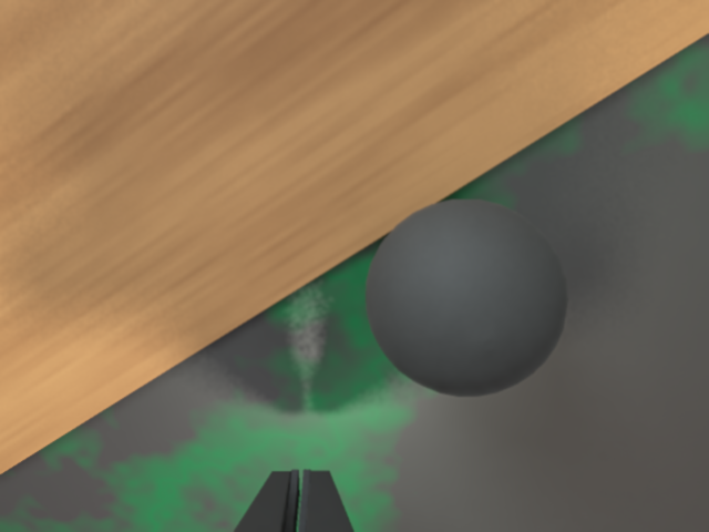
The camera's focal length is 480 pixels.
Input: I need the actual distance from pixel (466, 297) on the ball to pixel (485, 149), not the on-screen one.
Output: 4.7 cm
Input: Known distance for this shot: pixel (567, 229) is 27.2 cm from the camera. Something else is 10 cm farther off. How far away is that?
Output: 37.2 cm
